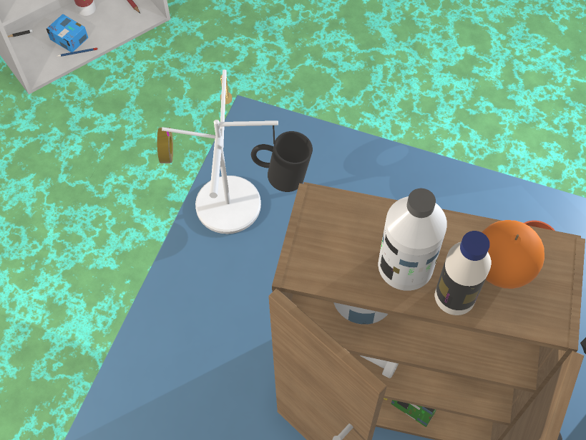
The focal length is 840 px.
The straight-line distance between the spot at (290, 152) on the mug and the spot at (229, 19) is 136.2 centimetres.
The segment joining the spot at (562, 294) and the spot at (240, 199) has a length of 76.8 centimetres.
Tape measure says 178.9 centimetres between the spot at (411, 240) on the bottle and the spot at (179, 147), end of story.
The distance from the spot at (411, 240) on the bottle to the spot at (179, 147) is 178.9 centimetres.
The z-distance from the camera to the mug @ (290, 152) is 163.8 centimetres.
